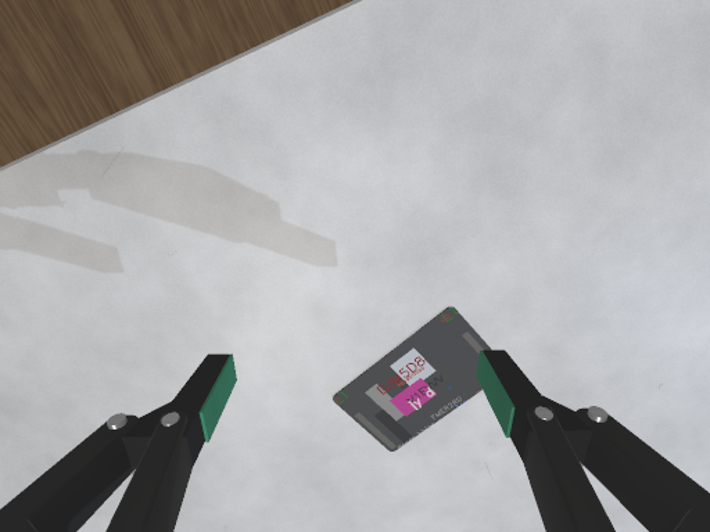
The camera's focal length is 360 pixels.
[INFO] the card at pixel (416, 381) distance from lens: 20 centimeters
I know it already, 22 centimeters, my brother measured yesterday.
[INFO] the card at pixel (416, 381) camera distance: 22 centimeters
